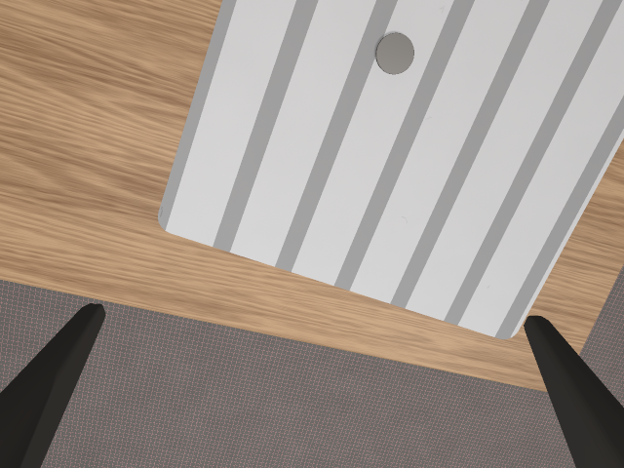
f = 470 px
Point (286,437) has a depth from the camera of 1188 mm.
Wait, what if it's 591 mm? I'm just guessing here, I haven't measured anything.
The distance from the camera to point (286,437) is 1188 mm.
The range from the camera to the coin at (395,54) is 275 mm.
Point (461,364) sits 347 mm from the camera.
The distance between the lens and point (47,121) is 271 mm.
